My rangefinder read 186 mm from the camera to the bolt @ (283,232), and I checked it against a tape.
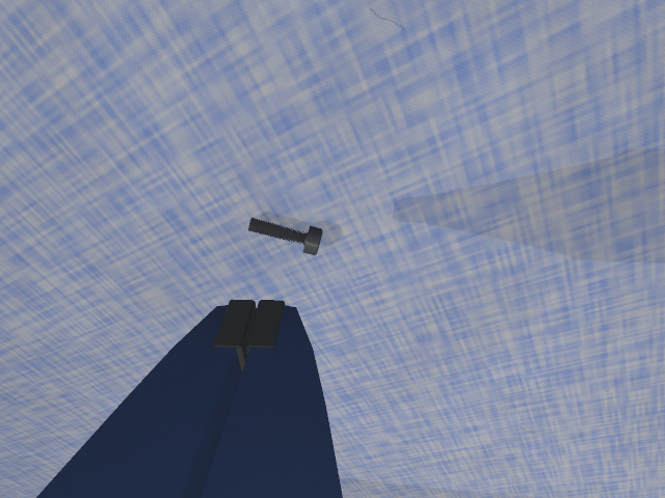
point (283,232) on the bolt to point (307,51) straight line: 89 mm
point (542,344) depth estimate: 232 mm
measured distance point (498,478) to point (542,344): 191 mm
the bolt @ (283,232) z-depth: 186 mm
